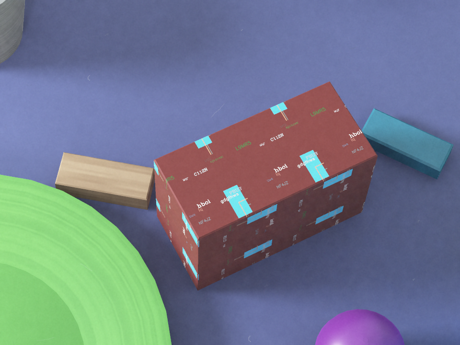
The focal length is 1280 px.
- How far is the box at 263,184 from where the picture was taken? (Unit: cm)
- about 77.6 centimeters
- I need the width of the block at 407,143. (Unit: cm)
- about 2.6 centimeters
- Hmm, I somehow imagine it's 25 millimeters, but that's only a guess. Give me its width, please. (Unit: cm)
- about 2.6 centimeters
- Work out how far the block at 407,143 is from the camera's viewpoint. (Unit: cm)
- about 87 centimeters
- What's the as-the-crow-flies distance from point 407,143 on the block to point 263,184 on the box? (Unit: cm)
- about 13.9 centimeters
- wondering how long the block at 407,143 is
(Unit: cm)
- about 6 centimeters
